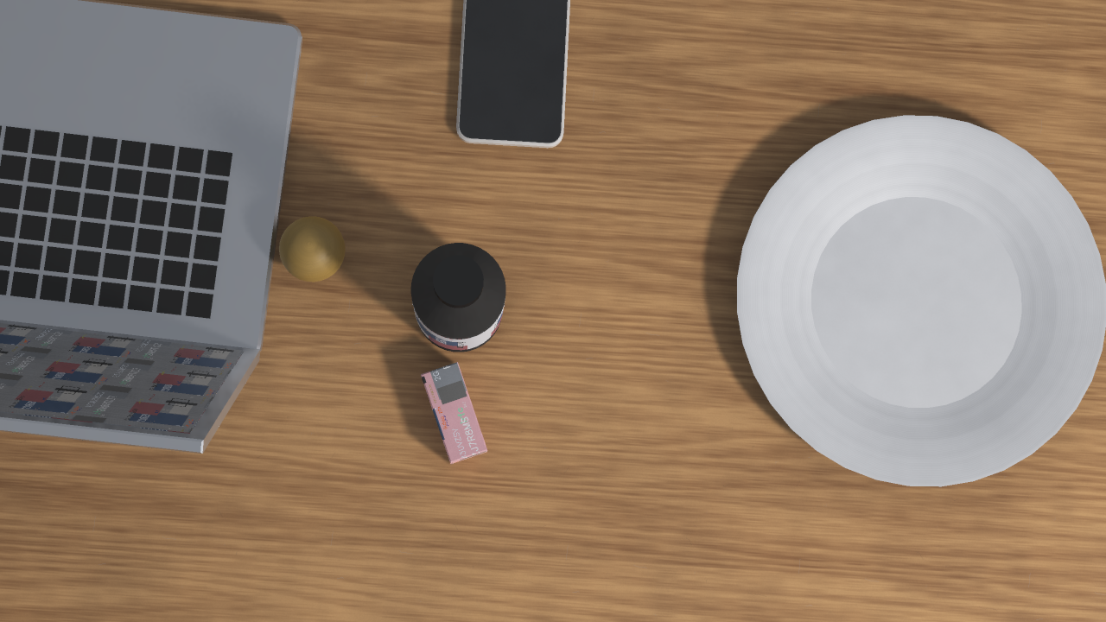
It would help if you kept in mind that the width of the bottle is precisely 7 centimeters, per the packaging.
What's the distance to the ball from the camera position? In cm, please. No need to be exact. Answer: 142 centimeters
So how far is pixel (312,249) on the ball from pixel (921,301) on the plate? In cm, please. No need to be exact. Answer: 50 centimeters
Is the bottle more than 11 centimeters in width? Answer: no
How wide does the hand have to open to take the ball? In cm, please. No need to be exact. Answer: 5 centimeters
